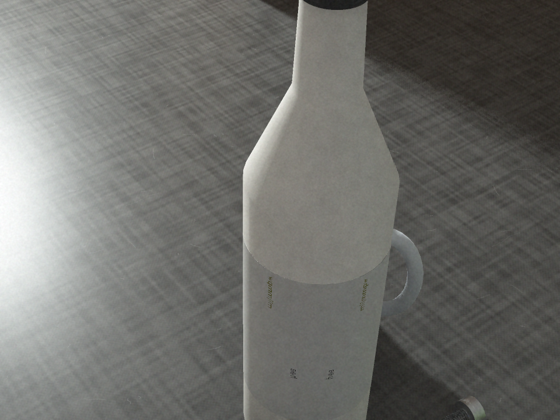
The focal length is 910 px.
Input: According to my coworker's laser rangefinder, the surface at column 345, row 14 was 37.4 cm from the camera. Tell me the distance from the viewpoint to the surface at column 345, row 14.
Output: 37.4 cm
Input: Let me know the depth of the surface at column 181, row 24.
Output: about 92.4 cm
